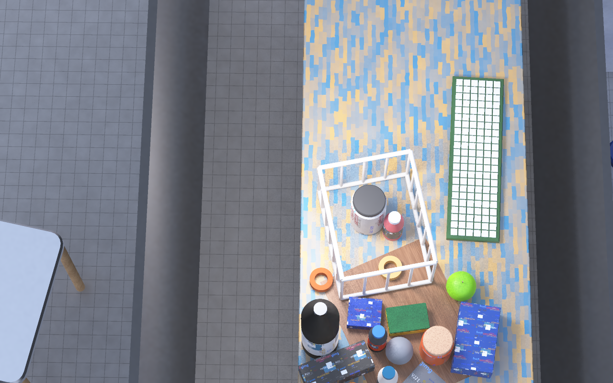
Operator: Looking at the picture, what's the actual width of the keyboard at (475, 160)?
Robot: 0.13 m
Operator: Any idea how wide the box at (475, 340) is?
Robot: 0.1 m
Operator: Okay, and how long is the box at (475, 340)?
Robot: 0.17 m
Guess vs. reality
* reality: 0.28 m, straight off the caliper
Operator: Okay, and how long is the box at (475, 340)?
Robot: 0.28 m
